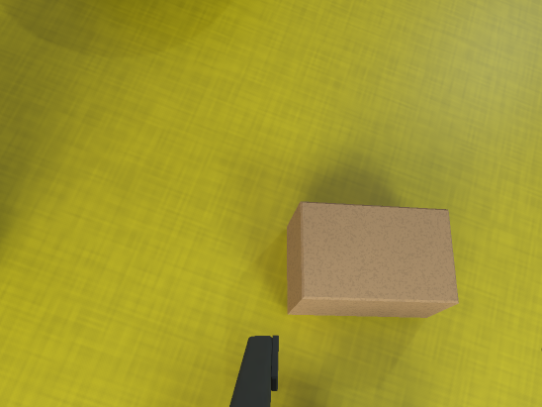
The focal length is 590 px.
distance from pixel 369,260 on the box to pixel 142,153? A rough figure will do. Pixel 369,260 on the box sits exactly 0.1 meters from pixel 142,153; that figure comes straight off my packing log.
0.1 meters.
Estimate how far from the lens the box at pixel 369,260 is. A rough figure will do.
0.2 meters.
